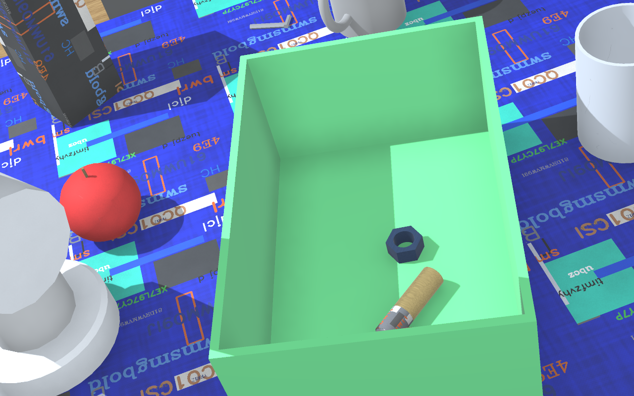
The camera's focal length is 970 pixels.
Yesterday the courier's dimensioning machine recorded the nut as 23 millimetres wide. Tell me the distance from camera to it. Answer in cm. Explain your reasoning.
Actual size ~ 2.3 cm (your figure)
Opposite edges: (387, 248), (423, 241)
Size in the image = sqrt((423 - 387)**2 + (248 - 241)**2) = 37 px
Distance = focal length * actual size / size in the image = 970 * 2.3 / 37 = 60.3 cm
